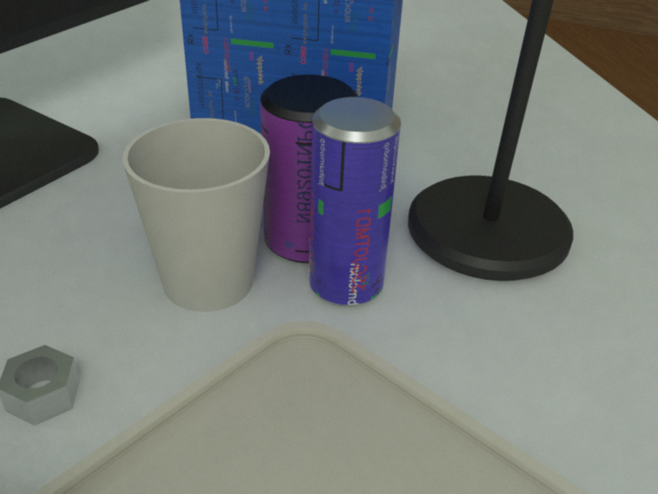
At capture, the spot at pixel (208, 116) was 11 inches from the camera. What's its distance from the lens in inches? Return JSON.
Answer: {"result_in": 11}
